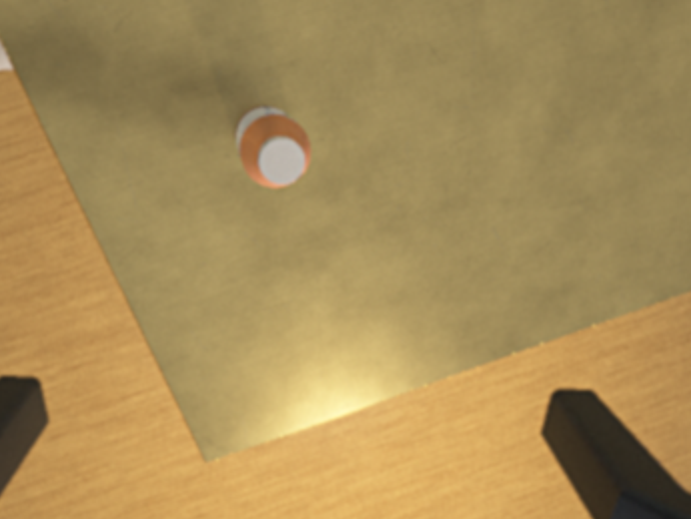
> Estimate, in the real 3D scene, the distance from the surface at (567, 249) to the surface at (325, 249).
about 10.3 inches
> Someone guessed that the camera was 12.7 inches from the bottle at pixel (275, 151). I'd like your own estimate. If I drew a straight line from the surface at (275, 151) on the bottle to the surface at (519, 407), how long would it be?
about 61.8 inches
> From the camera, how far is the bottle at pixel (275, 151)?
about 12.4 inches
